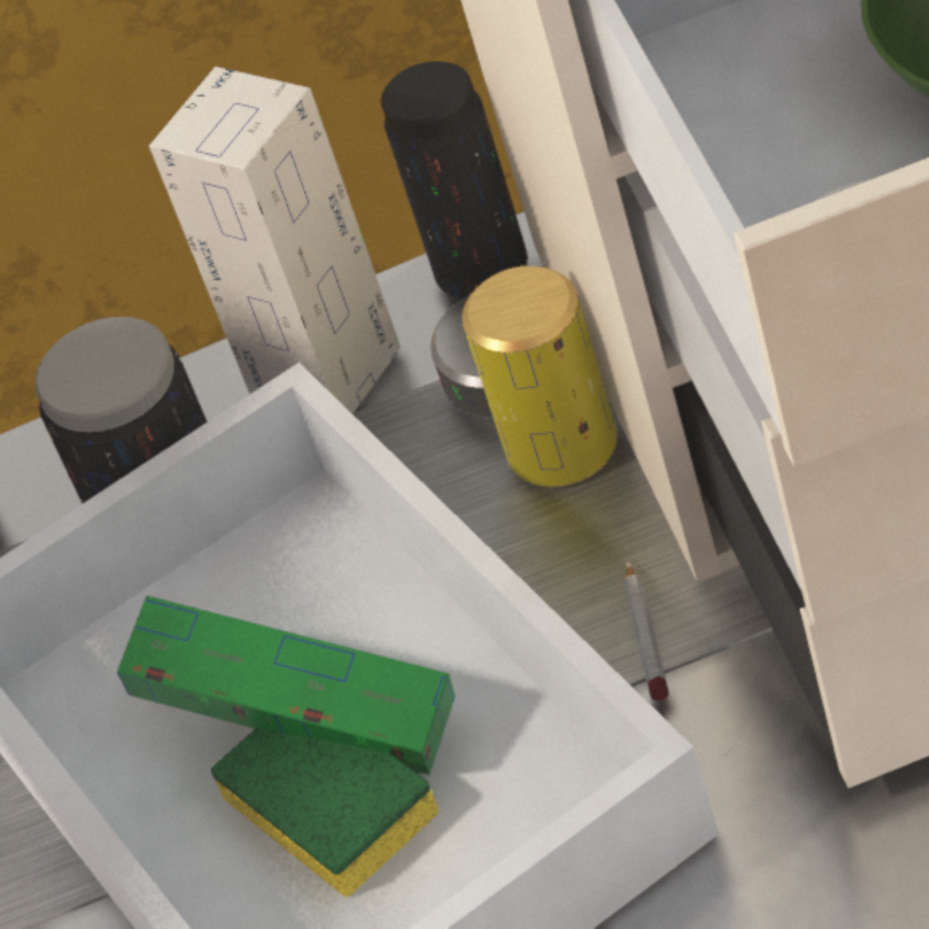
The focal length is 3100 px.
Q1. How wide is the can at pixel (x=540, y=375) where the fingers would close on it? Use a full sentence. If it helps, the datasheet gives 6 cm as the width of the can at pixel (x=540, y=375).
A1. Width-wise, the can at pixel (x=540, y=375) comes in at 6 cm.

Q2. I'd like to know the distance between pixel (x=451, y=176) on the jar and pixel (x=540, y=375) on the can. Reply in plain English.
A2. Straight-line distance, pixel (x=451, y=176) on the jar to pixel (x=540, y=375) on the can: 16 cm.

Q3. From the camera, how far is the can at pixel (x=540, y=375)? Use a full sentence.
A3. The z-distance from the camera to the can at pixel (x=540, y=375) is 164 cm.

